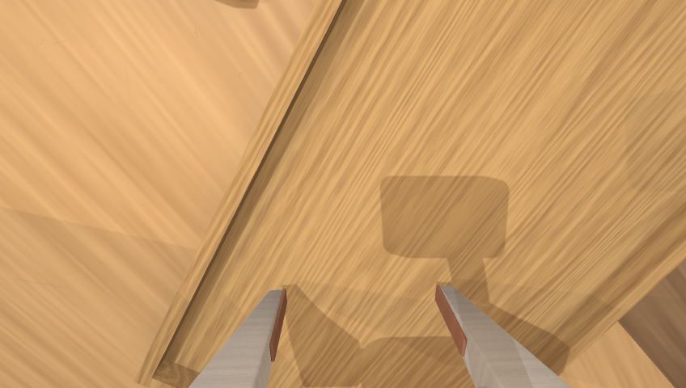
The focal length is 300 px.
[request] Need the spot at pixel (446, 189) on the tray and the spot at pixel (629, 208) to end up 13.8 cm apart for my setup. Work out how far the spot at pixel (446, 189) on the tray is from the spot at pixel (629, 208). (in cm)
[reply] ~7.8cm
